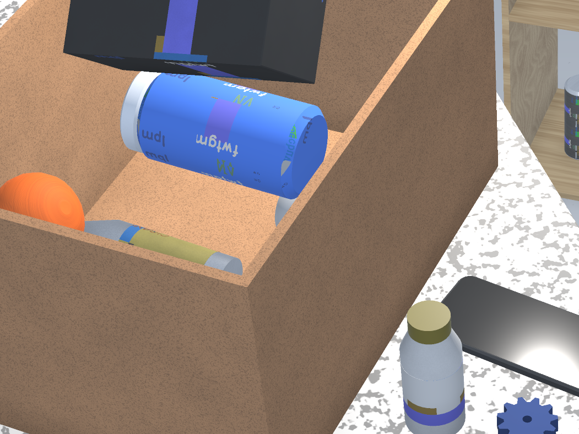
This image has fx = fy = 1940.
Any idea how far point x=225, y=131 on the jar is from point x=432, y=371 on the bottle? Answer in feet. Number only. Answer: 0.8
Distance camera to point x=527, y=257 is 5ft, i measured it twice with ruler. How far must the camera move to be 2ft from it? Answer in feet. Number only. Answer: 3
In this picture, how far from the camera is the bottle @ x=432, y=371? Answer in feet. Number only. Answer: 4.4
